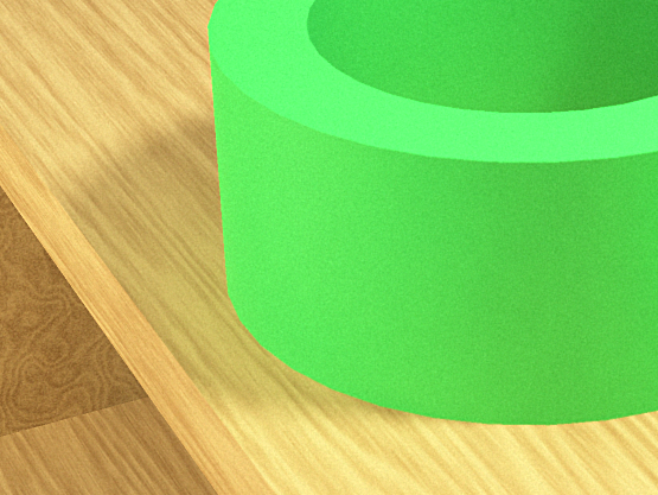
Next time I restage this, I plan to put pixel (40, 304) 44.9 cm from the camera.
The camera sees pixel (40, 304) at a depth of 60.8 cm.
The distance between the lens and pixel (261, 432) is 36.1 cm.
